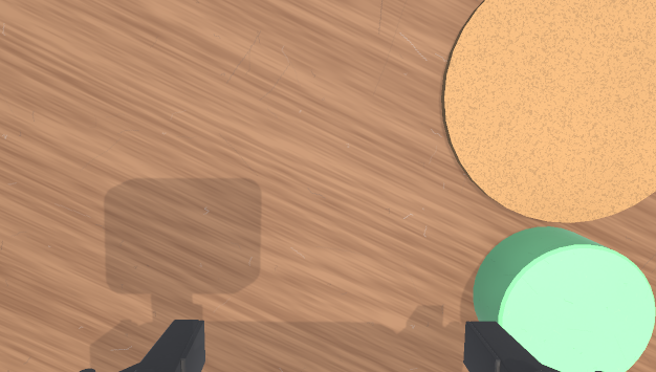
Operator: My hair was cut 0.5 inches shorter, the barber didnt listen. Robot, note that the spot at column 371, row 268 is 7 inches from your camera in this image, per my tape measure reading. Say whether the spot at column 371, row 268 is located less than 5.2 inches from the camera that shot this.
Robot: no
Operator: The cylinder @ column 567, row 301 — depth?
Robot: 6.1 inches
